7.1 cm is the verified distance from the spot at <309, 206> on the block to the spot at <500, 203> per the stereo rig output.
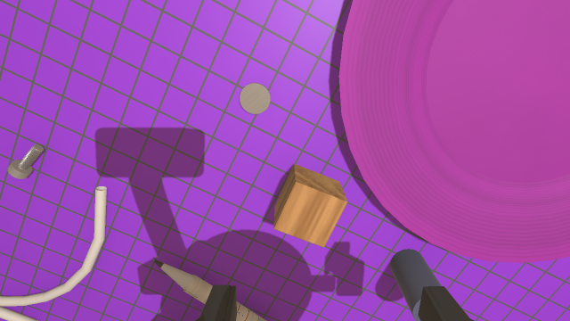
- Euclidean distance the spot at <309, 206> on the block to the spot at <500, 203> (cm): 7.1
